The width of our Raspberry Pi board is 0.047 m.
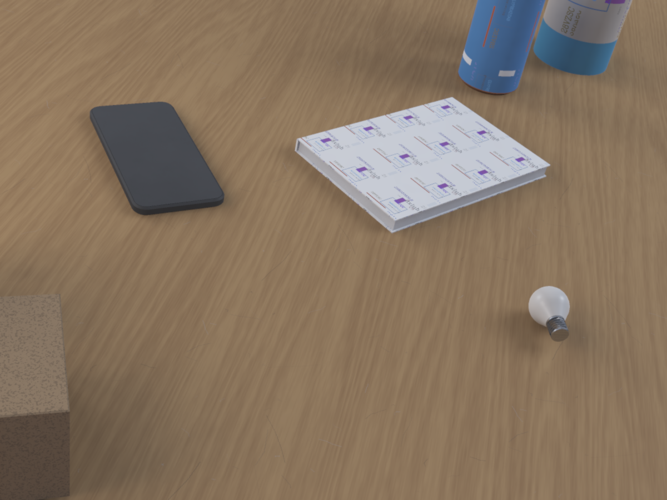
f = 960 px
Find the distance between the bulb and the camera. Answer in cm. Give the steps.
Real size ≈ 2.7 cm
Edges: (530, 313), (568, 313)
Size in pixels = 568 - 530 = 38 px
Distance = focal length · real size / size in pixels = 960 · 2.7 / 38 = 68.2 cm
